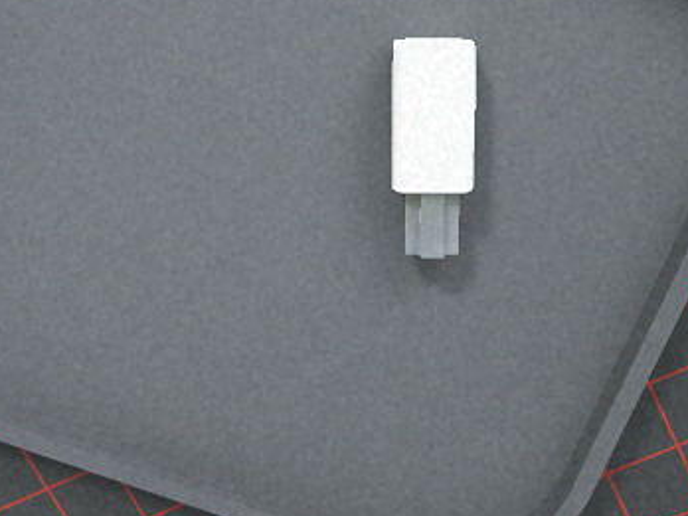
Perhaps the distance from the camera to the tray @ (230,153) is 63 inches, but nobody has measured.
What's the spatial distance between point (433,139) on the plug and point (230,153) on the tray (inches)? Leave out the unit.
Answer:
1.9
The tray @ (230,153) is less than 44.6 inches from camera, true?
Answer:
Yes.
